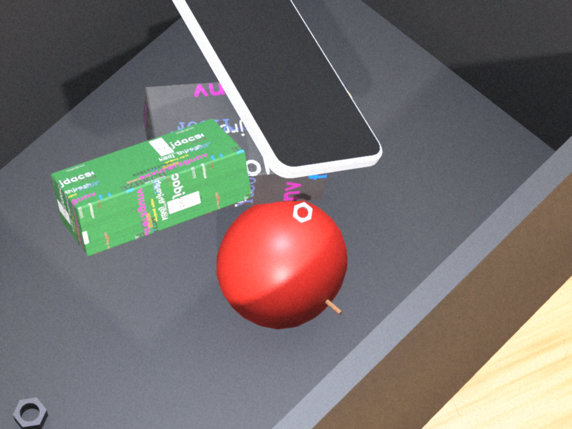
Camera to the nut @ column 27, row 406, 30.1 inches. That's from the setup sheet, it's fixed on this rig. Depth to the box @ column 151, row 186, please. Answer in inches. That's 27.3 inches.
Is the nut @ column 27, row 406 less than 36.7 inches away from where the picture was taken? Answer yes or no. Yes.
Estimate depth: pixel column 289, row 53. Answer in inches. It's 30.3 inches away.
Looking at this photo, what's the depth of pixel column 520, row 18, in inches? The depth is 30.4 inches.
